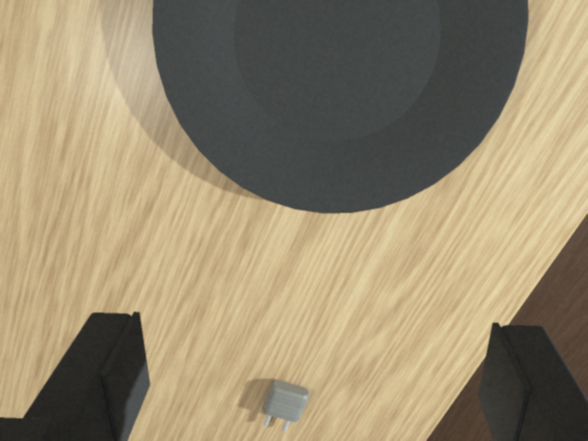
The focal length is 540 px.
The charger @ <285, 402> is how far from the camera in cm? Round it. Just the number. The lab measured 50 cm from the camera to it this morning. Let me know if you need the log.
50
